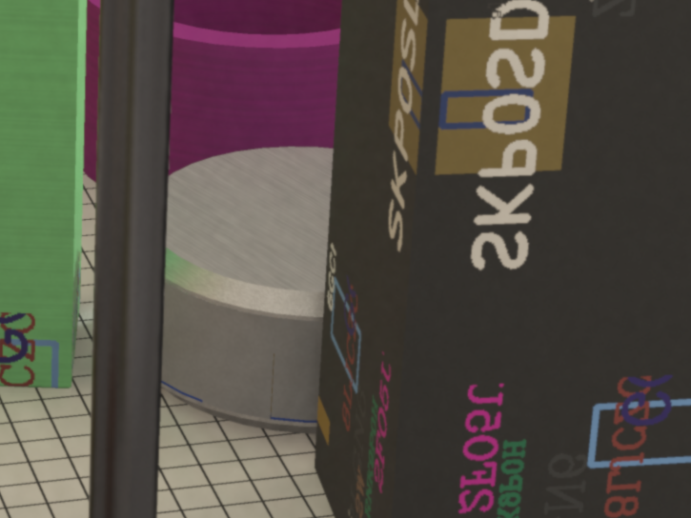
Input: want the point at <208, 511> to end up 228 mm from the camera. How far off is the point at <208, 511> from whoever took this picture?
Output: About 657 mm.
